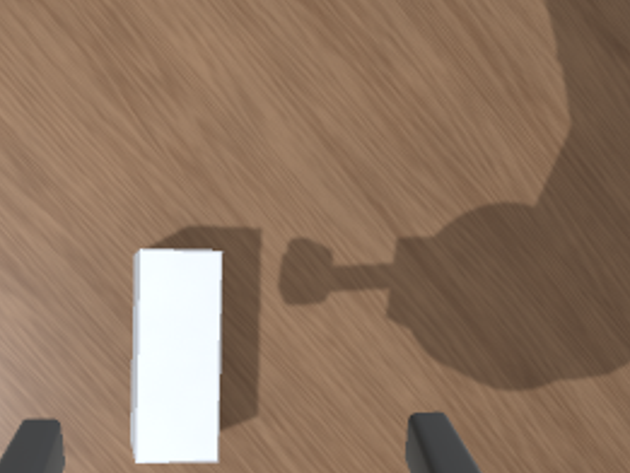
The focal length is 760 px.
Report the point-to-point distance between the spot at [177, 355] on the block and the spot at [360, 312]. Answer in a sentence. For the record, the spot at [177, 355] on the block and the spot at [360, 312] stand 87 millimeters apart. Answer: Between the spot at [177, 355] on the block and the spot at [360, 312], the distance is 87 millimeters.
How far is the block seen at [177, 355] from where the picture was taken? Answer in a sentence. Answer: The z-distance from the camera to the block seen at [177, 355] is 236 millimeters.
